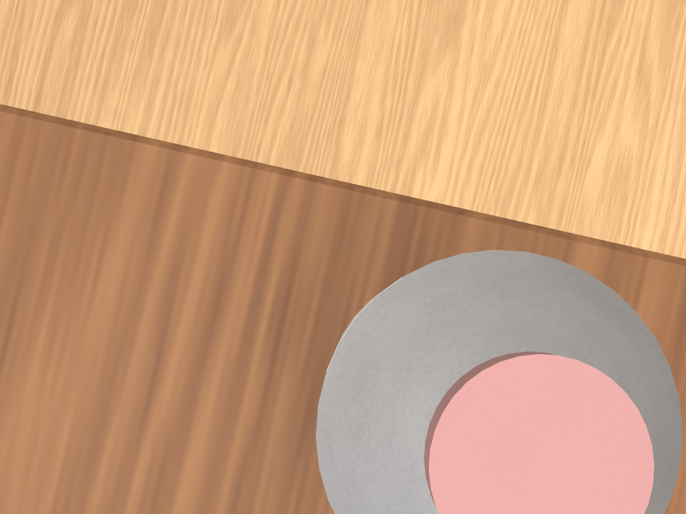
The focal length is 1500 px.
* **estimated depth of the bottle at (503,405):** 19.9 centimetres
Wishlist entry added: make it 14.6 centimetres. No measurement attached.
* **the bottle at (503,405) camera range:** 19.9 centimetres
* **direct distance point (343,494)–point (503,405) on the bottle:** 5.8 centimetres
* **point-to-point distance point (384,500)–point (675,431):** 5.2 centimetres
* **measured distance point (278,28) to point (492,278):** 94.4 centimetres
